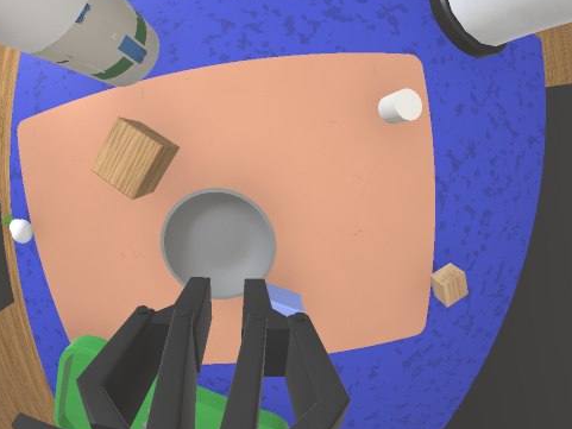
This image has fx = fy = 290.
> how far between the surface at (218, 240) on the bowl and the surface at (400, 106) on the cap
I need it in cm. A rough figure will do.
17 cm.
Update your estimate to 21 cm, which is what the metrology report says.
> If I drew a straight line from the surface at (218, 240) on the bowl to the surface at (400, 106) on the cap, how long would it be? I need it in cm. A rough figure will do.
21 cm.
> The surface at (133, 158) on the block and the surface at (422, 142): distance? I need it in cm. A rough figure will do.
28 cm.
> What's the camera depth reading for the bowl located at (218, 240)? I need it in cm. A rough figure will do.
28 cm.
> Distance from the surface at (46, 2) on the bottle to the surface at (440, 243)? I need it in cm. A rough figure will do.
40 cm.
